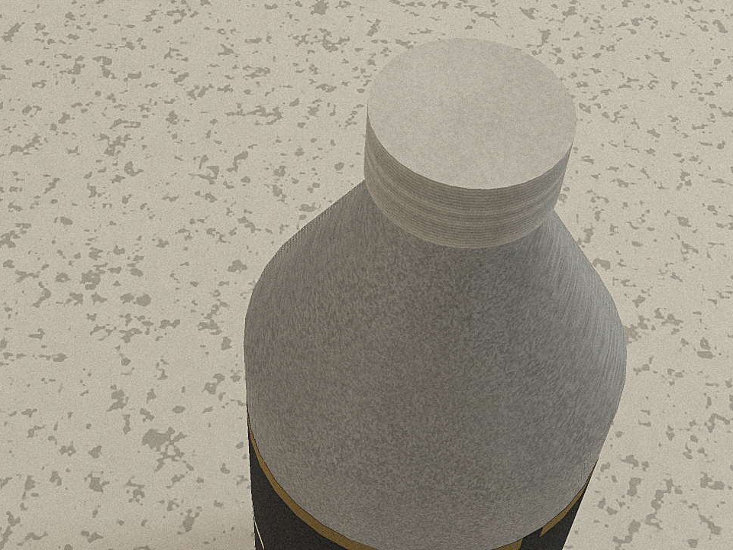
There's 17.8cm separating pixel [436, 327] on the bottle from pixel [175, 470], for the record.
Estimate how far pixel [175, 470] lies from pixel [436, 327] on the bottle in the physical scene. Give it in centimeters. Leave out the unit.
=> 17.8
